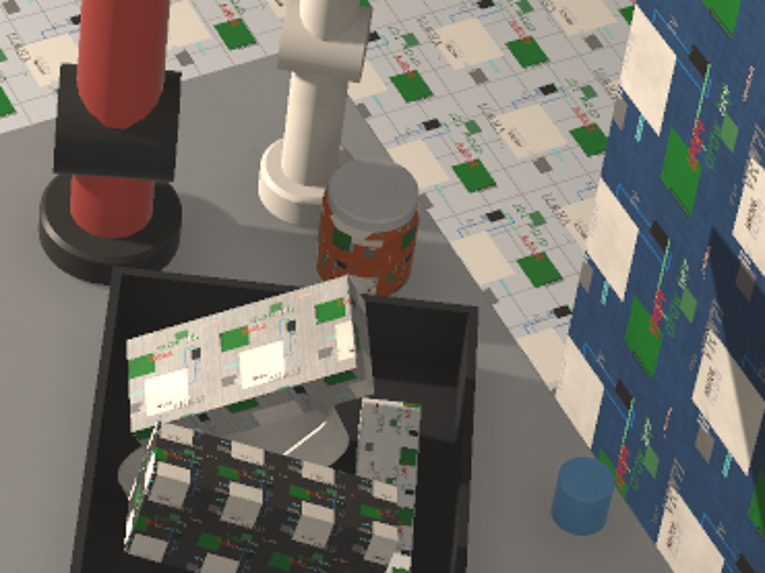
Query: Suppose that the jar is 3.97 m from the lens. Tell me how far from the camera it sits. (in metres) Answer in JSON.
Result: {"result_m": 3.97}
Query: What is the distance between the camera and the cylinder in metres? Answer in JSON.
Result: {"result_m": 3.8}
